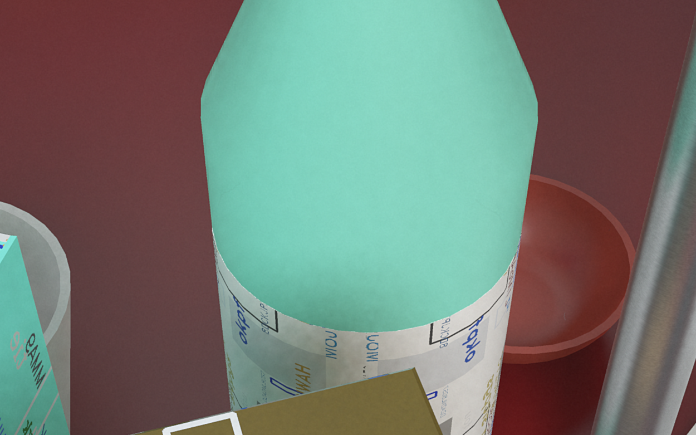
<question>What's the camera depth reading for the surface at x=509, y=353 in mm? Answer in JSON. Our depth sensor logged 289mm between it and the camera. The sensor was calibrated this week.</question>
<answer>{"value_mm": 289}</answer>
